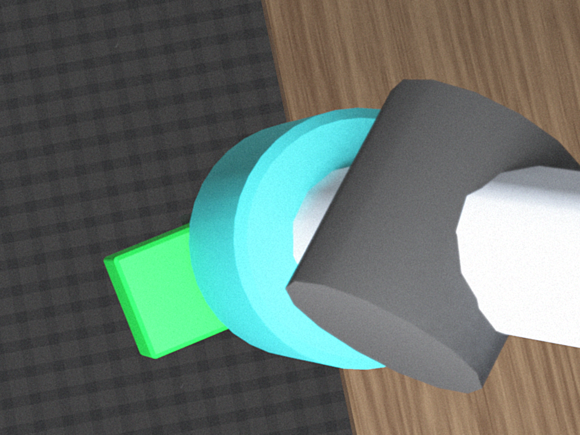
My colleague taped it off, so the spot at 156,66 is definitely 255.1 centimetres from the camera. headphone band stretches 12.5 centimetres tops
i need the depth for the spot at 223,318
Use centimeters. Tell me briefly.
Depth: 96.2 centimetres.
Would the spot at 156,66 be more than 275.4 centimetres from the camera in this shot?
nope
